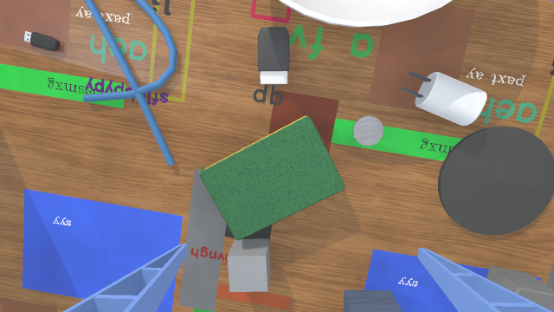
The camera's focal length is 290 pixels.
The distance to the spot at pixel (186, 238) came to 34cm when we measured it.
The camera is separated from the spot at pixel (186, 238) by 34cm.
